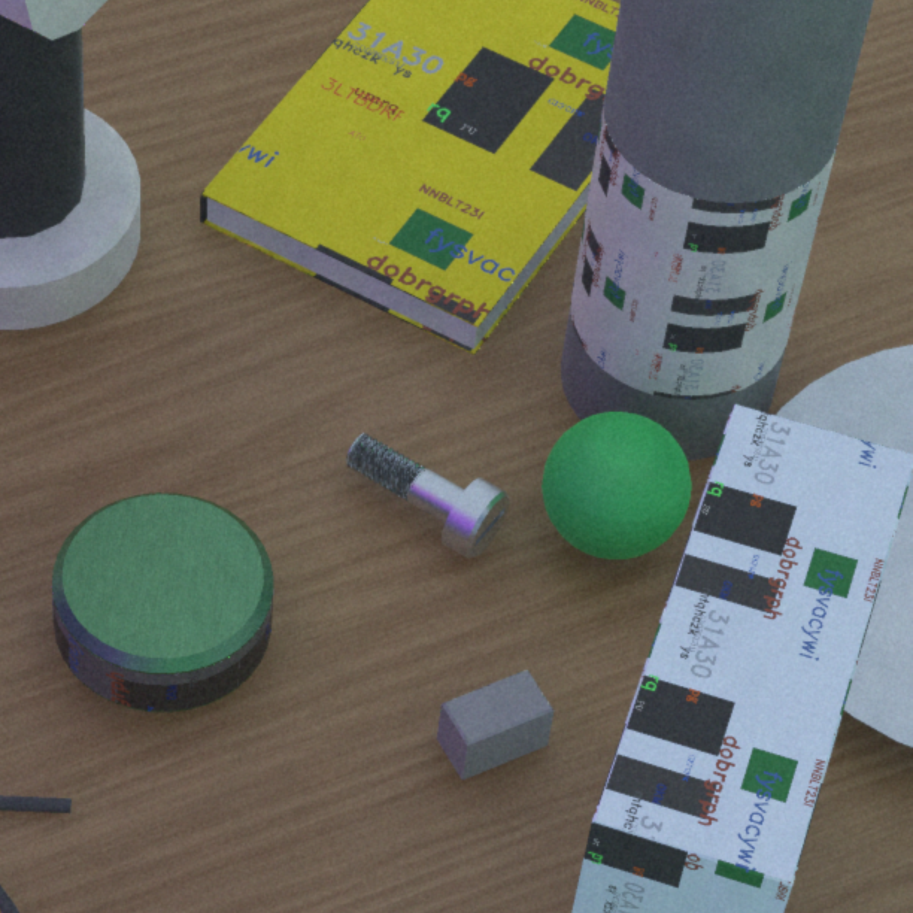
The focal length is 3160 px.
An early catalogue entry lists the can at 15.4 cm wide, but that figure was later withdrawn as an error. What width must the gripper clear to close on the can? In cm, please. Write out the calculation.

Depth ≈ 120.1 cm
Opposite edges: (52, 602), (272, 602)
Apparent size = 272 - 52 = 220 px
True size = depth · apparent size / focal length = 120.1 · 220 / 3160 = 8.4 cm
